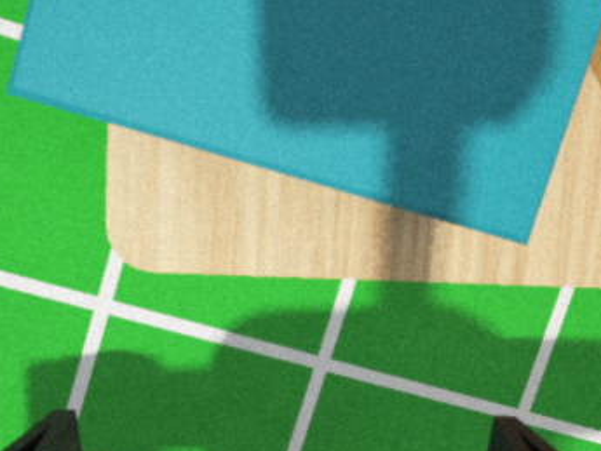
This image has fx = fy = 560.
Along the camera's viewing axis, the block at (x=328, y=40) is 10 centimeters out.
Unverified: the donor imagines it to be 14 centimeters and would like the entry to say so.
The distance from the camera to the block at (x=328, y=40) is 10 centimeters.
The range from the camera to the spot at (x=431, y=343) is 16 centimeters.
